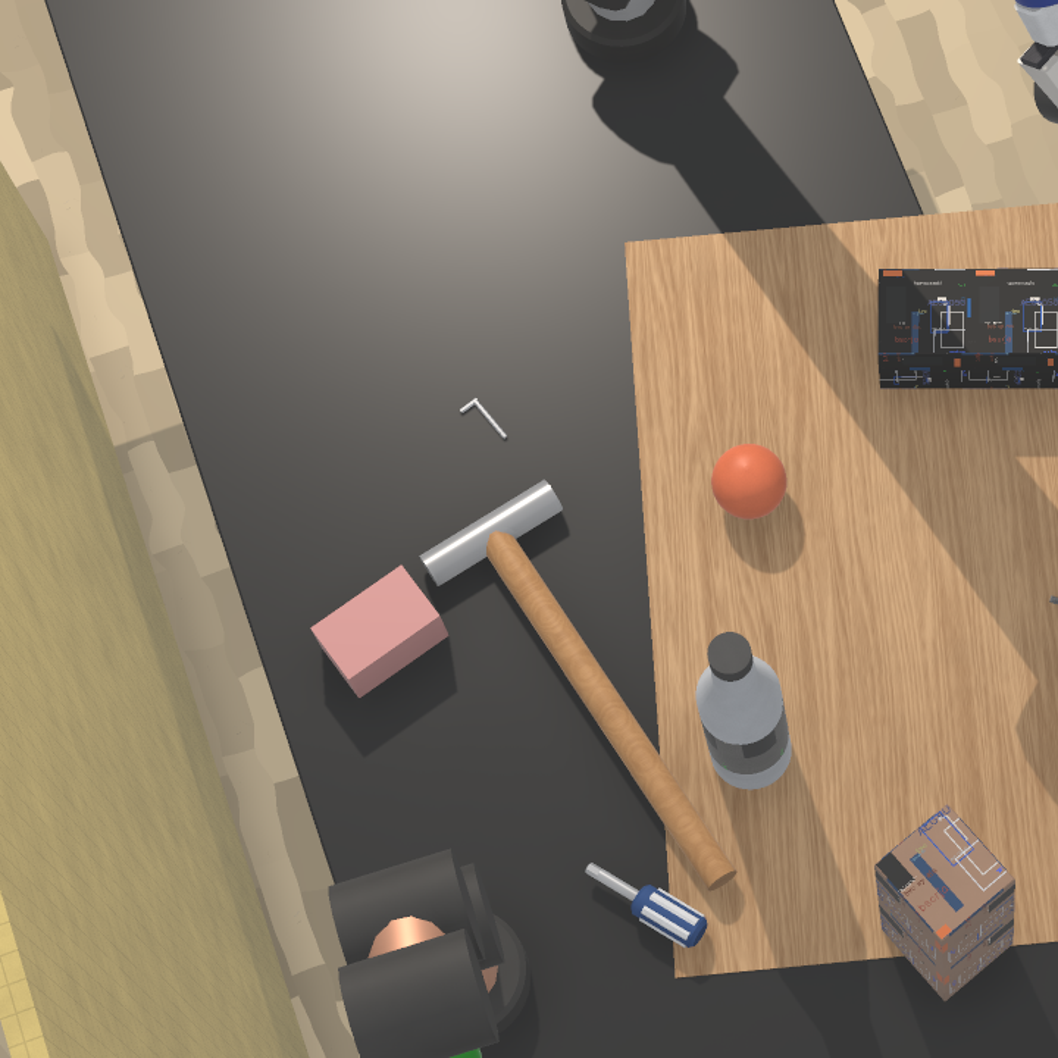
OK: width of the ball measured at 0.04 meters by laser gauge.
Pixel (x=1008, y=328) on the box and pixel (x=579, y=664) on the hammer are 0.29 meters apart.
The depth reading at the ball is 1.85 meters.
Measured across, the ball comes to 0.04 meters.
